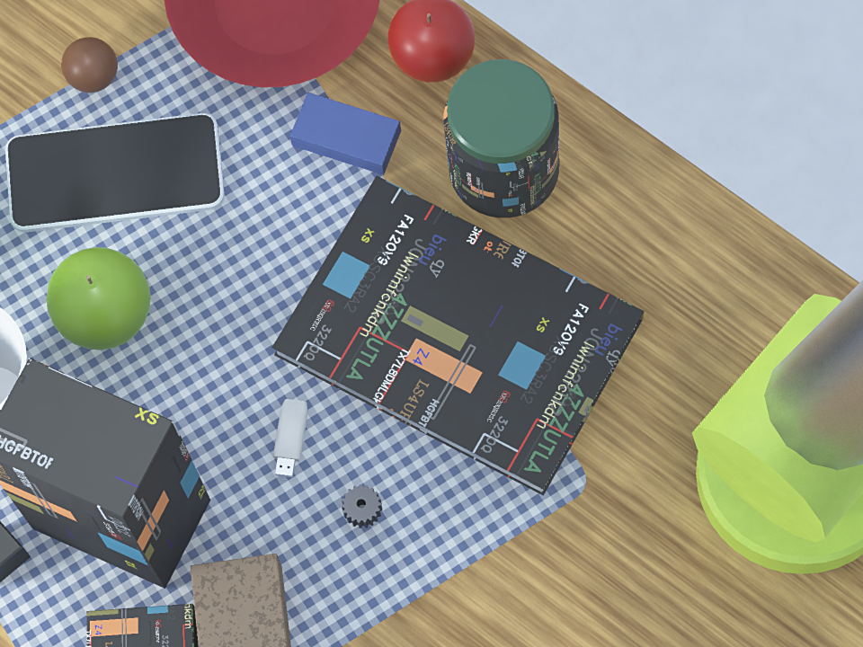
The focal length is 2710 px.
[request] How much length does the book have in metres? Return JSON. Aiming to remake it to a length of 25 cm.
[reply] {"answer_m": 0.21}
